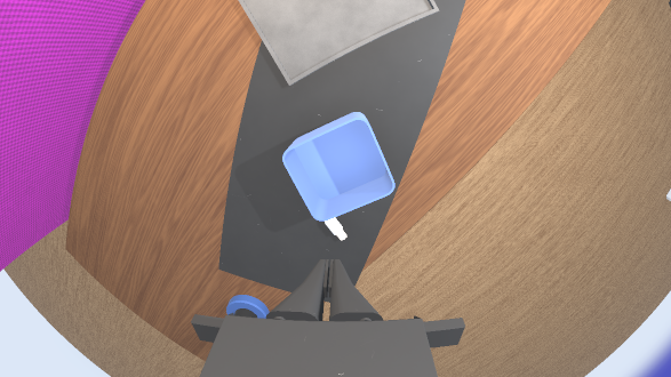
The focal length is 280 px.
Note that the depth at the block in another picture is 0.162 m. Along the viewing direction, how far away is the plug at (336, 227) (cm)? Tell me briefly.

I'd estimate 43.9 centimeters.

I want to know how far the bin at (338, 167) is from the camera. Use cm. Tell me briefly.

The depth is 41.5 centimeters.

